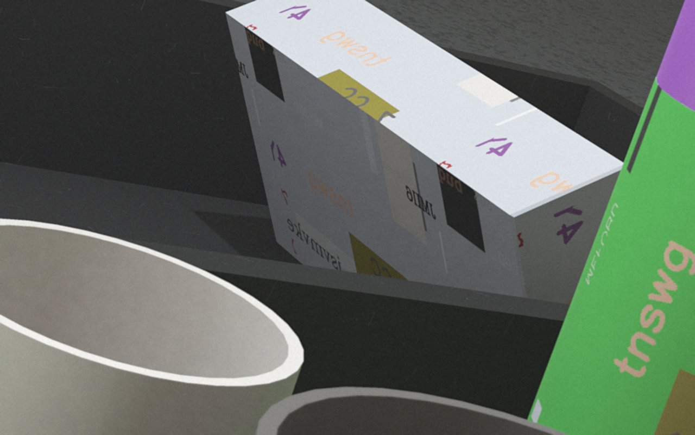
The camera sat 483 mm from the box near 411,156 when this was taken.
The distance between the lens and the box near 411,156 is 483 mm.
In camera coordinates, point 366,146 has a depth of 505 mm.
